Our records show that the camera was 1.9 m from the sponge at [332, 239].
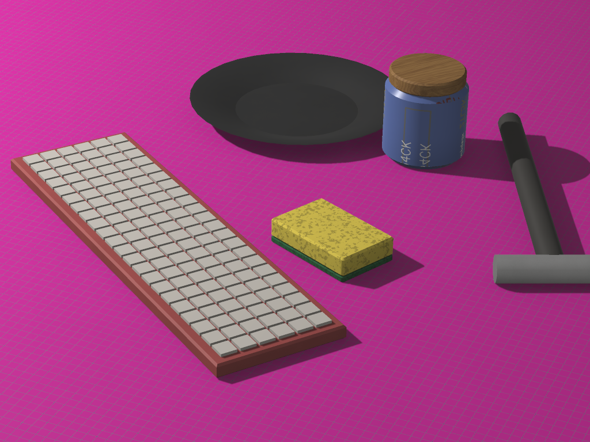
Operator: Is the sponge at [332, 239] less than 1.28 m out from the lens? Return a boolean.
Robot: False
